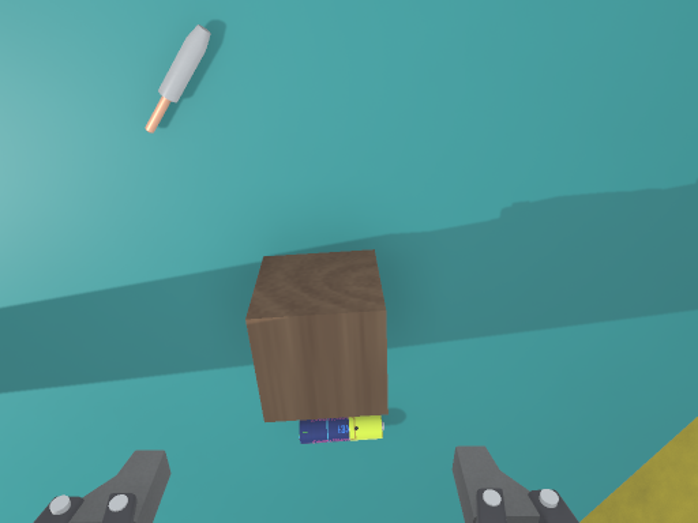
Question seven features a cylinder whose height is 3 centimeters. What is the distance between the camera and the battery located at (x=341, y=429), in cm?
28
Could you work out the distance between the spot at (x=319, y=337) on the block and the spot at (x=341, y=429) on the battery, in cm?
11
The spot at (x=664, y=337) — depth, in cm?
27
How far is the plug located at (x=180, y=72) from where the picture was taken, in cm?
19
